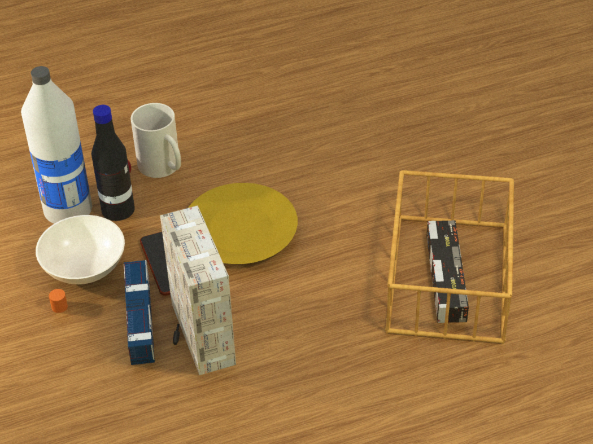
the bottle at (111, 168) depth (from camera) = 218 centimetres
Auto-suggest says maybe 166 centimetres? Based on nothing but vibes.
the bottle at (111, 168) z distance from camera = 218 centimetres
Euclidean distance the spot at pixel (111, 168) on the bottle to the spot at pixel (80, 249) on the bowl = 15 centimetres
